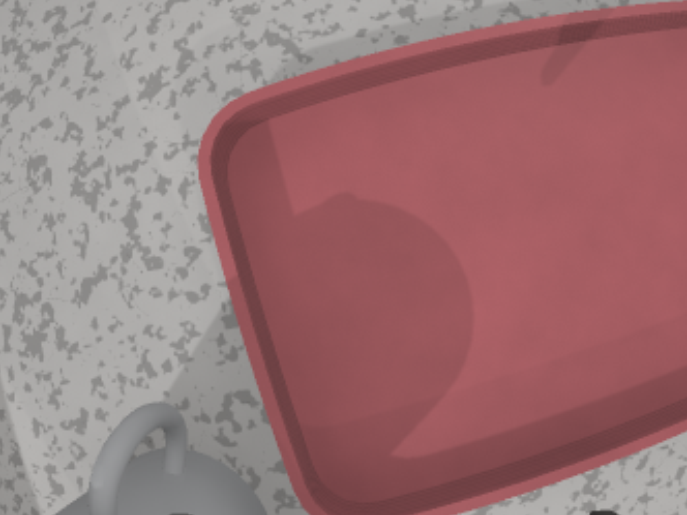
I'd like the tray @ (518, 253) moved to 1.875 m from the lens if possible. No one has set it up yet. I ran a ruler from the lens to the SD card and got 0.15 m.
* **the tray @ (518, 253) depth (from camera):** 0.221 m
